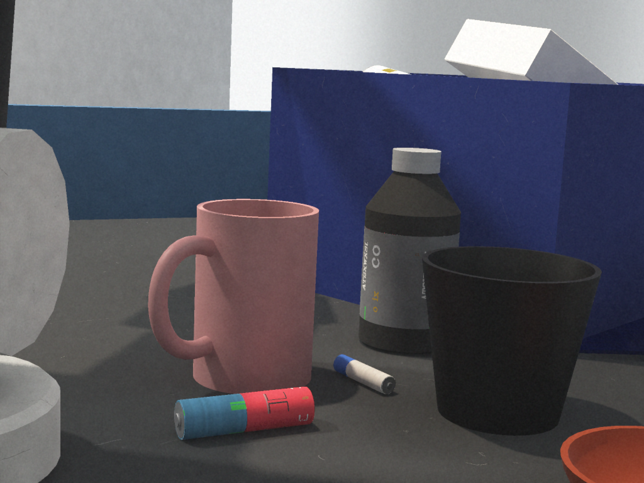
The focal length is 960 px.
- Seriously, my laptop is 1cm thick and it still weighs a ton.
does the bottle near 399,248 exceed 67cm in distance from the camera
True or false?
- false
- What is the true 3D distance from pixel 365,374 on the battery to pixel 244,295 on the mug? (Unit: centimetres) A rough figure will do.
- around 8cm
